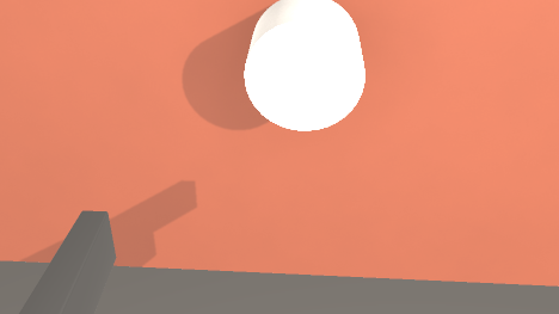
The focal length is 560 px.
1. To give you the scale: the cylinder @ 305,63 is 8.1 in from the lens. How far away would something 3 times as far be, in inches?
24.3
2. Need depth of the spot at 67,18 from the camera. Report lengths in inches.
9.2
